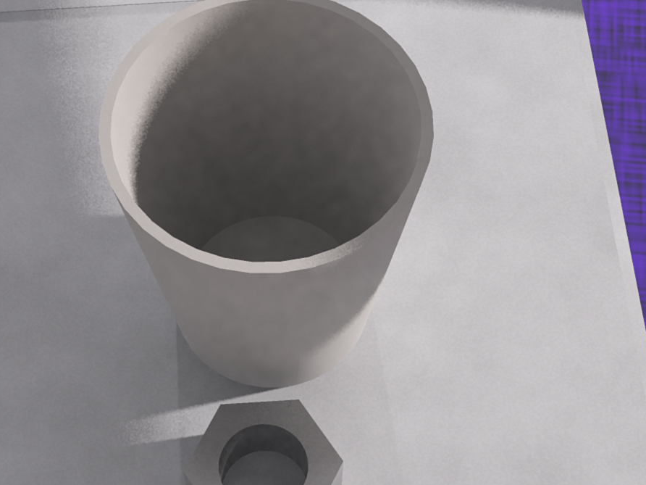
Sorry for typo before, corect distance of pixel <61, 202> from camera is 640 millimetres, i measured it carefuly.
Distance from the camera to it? 640 millimetres
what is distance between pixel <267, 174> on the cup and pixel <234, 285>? ~117 millimetres
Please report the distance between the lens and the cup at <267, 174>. ~611 millimetres
